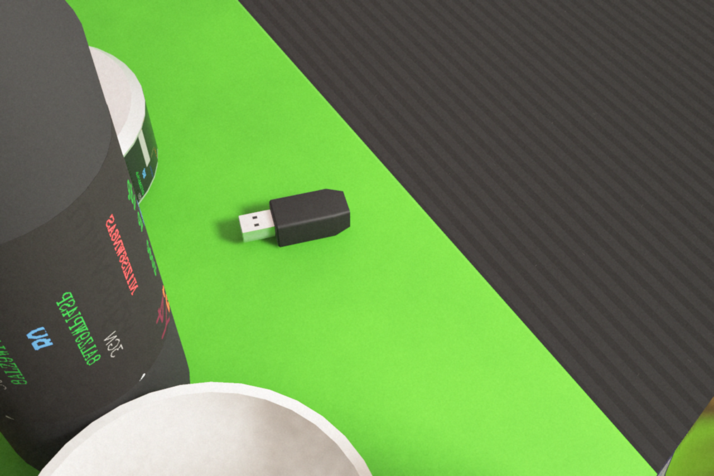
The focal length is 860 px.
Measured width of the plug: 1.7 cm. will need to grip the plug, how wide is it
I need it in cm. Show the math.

True span = 1.7 cm (from the question)
So the width is 1.7 cm.
